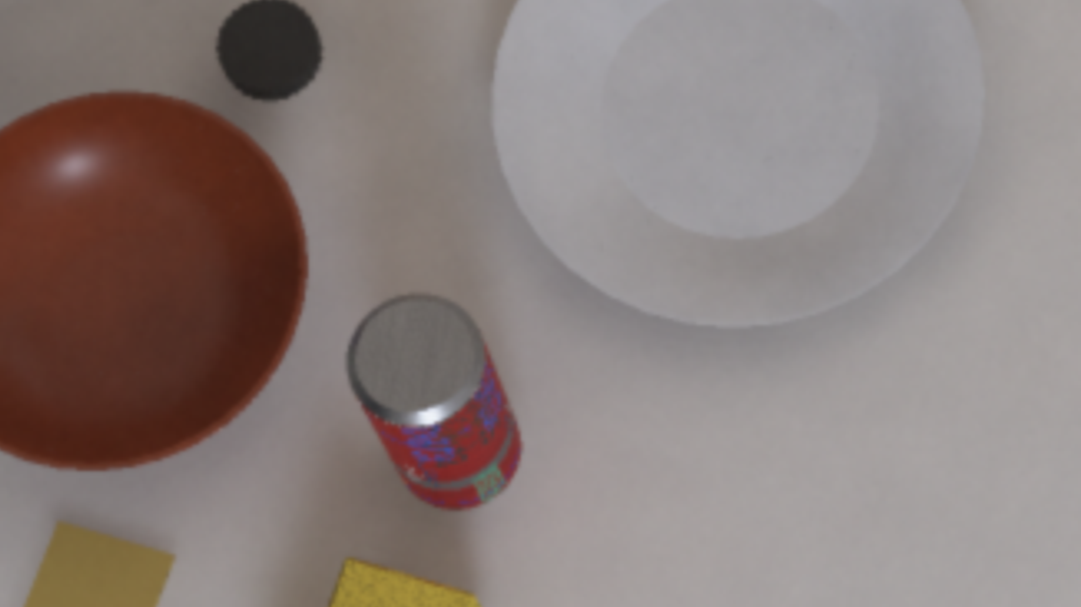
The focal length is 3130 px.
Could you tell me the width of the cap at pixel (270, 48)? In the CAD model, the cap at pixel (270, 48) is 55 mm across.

55 mm

